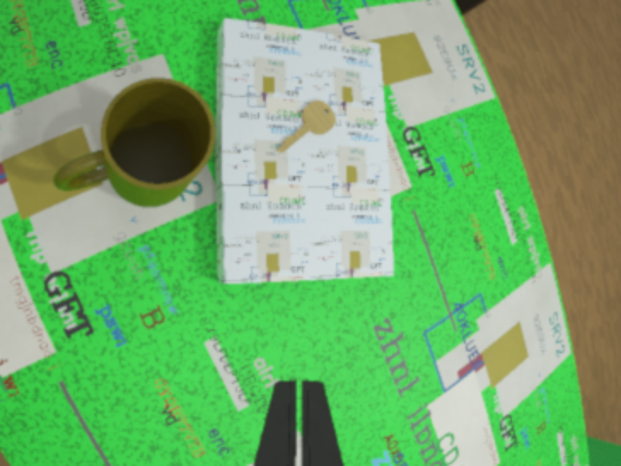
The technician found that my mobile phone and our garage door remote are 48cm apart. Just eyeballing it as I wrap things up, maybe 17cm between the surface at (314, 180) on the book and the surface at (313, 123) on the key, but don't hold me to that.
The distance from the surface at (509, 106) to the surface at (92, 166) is 190cm.
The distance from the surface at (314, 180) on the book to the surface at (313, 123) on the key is 5cm.
